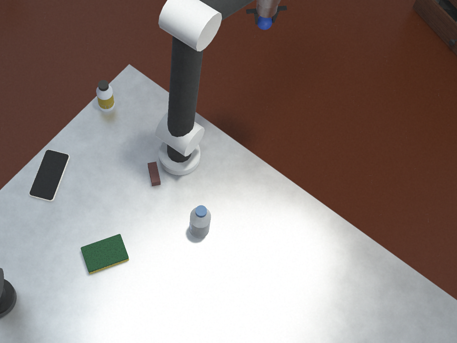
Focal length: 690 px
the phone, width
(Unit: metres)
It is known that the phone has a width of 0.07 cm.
It looks closer to 0.07 m, so I'd double-check that 0.07 cm.
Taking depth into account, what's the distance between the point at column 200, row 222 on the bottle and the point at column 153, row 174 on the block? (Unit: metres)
Straight line: 0.23 m.
